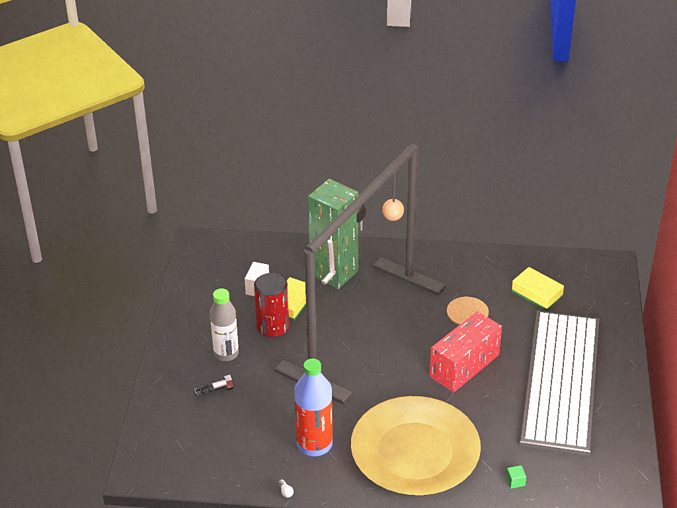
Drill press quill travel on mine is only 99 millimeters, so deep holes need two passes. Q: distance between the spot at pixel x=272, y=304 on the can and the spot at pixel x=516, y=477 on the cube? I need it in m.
0.59
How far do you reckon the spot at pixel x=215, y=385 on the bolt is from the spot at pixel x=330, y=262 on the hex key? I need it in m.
0.34
